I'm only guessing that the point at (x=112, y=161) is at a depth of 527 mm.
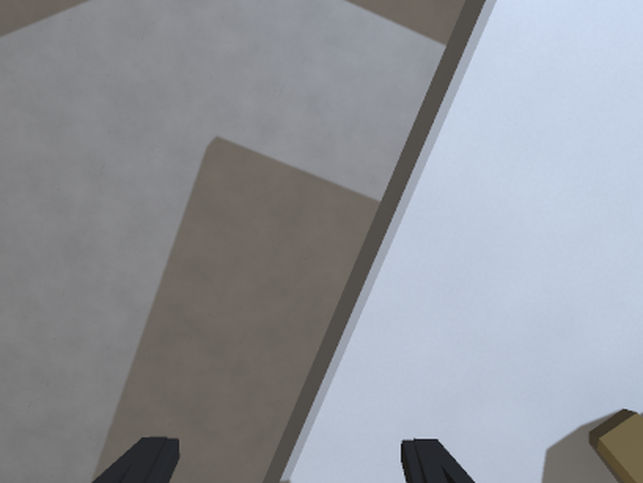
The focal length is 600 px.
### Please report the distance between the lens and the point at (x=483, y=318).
About 158 mm.

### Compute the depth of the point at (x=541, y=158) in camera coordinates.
About 150 mm.

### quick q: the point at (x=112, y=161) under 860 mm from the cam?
No.

